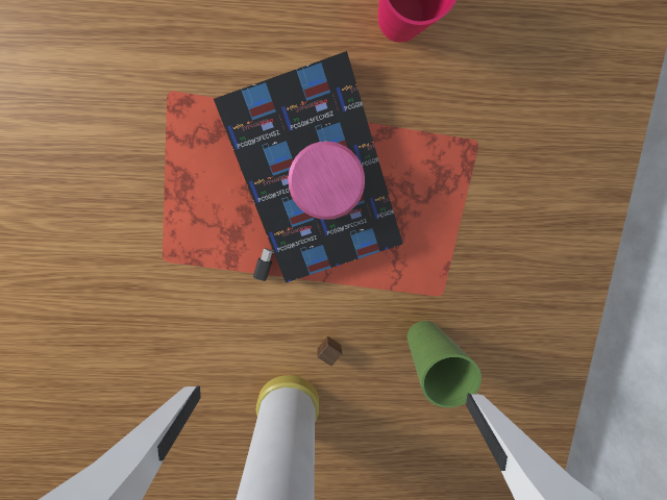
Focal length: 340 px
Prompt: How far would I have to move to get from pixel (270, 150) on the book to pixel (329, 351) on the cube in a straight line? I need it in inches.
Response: 10.6 in

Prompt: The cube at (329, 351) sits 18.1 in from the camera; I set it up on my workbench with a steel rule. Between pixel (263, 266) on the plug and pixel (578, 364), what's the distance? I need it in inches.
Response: 19.1 in

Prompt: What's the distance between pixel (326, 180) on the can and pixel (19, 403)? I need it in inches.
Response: 21.5 in

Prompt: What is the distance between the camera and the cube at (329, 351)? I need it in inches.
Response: 18.1 in

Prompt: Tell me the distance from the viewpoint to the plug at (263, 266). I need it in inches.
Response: 17.2 in

